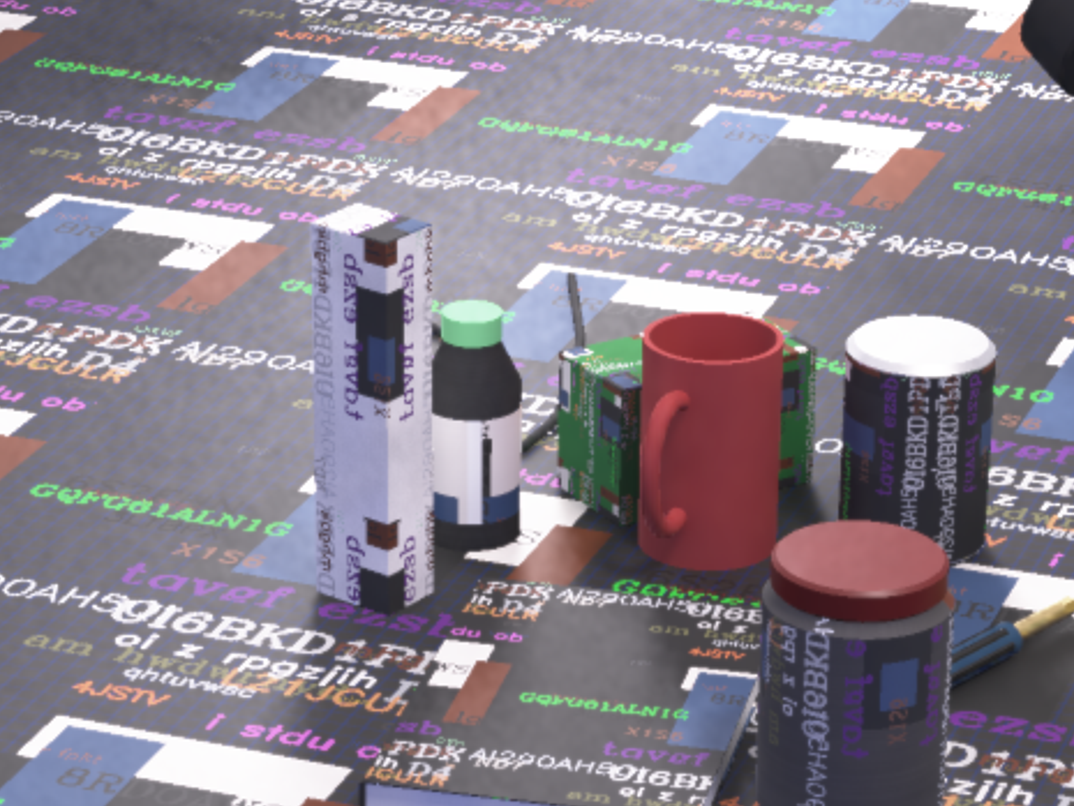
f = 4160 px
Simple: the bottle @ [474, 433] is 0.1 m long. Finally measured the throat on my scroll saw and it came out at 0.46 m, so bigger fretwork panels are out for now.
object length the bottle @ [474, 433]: 0.1 m
